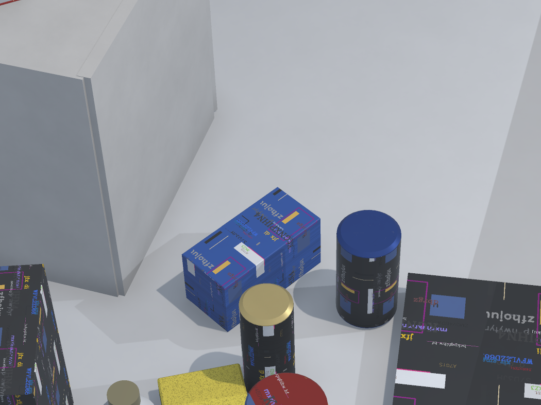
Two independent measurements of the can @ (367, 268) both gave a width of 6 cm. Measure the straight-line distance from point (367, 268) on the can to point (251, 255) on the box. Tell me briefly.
Straight line: 12 cm.

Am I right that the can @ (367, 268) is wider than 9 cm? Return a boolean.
False

